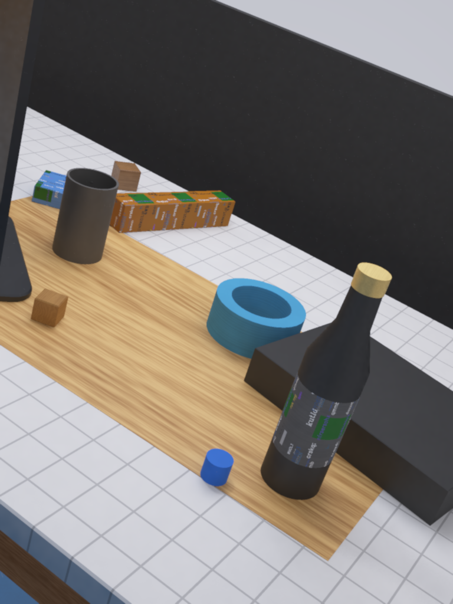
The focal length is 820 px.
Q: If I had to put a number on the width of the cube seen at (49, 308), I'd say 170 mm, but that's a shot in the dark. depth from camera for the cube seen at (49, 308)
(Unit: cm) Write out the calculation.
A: Physical span ≈ 3.6 cm
Endpoints: (34, 302), (64, 313)
Span in pixels = √((64 - 34)² + (313 - 302)²) = 32 px
Depth = focal length · physical span / span in pixels = 820 · 3.6 / 32 = 92.2 cm
